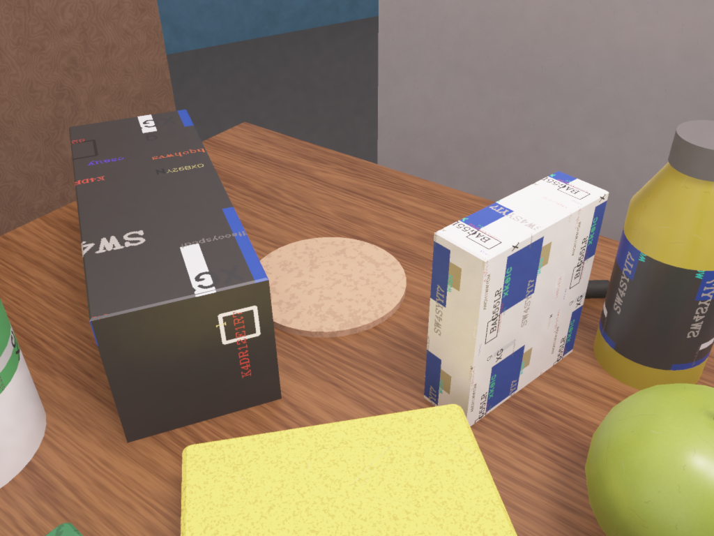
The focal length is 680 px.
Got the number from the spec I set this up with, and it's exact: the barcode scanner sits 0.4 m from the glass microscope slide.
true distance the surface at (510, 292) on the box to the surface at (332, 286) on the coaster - 0.134 m
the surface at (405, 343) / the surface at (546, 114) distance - 0.385 m
